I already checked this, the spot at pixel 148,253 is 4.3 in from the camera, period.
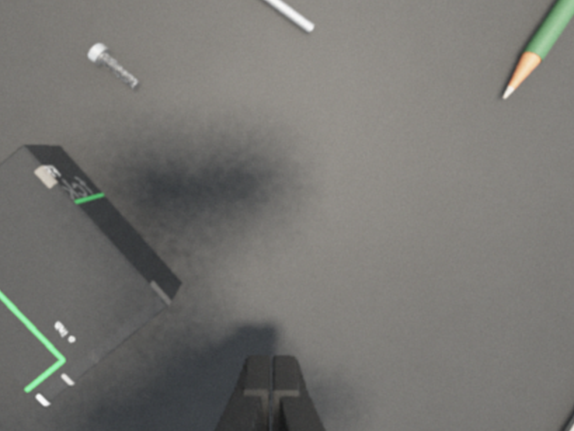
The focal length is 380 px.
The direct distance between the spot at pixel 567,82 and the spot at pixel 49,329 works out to 6.4 in.
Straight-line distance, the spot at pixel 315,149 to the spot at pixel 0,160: 3.6 in.
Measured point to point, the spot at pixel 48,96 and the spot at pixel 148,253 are 2.1 in apart.
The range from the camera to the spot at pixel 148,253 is 4.3 in.
